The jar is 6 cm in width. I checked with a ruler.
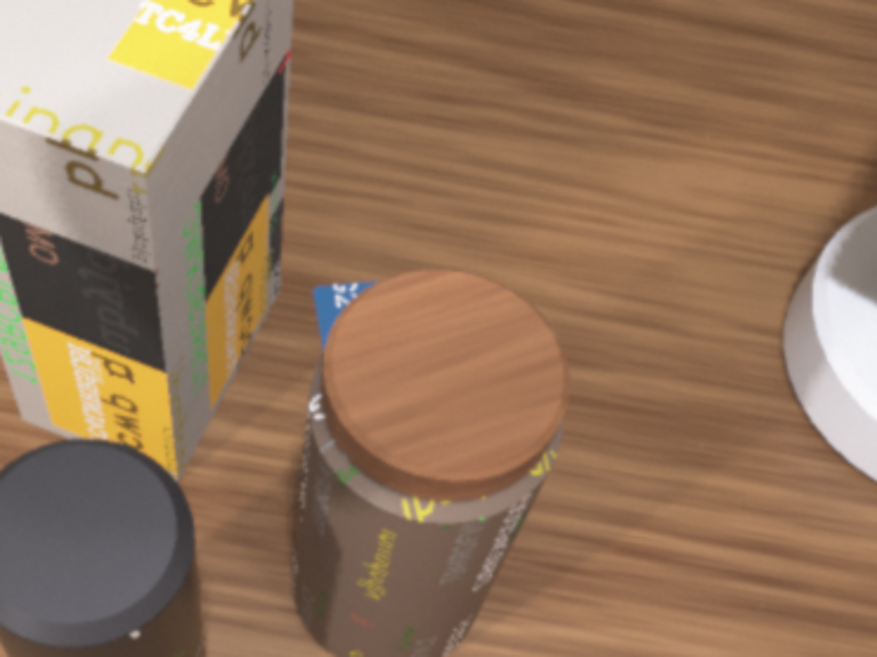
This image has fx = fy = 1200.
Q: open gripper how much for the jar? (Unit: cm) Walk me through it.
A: Real size = 6.0 cm (given)
So the width is 6.0 cm.
